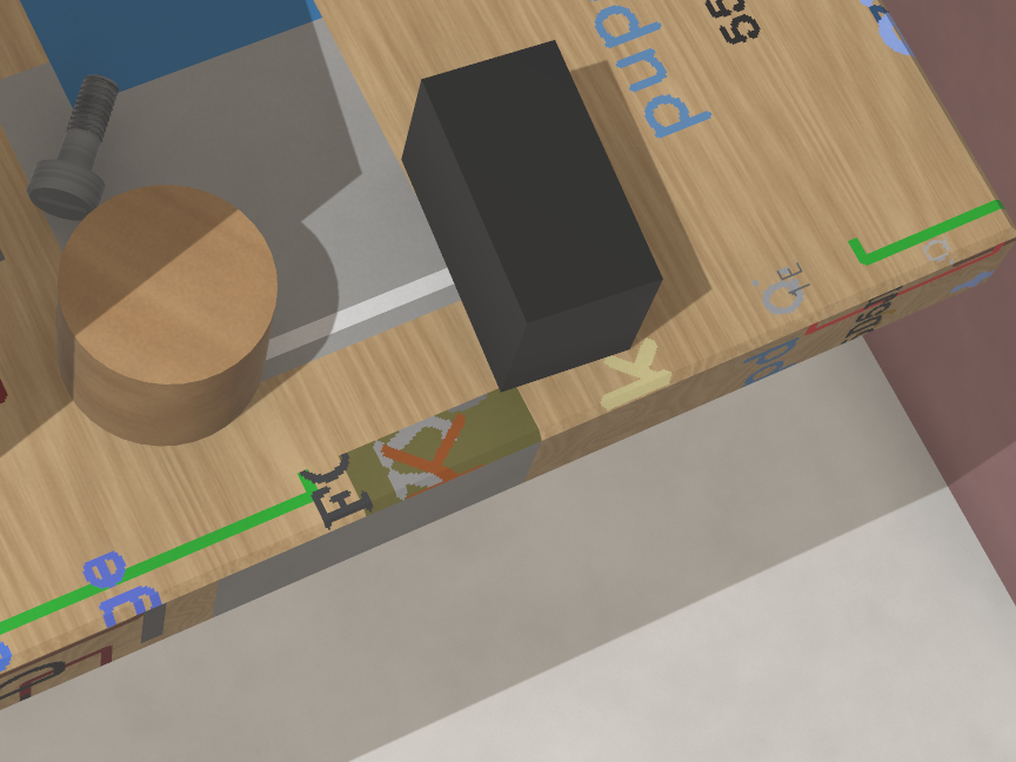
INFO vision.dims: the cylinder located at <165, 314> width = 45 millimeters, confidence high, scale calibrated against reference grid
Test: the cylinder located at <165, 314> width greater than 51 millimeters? Nope
